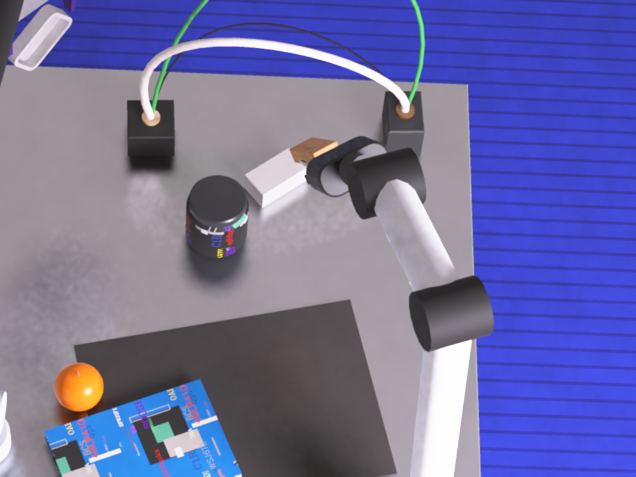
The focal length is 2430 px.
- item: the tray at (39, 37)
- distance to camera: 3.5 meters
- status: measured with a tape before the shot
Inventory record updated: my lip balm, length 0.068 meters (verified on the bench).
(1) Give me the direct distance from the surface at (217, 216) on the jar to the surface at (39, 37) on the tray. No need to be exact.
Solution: Approximately 0.4 meters
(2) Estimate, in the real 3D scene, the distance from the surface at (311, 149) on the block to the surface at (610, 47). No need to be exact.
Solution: Approximately 1.8 meters
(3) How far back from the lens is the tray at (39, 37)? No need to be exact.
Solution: 3.5 meters
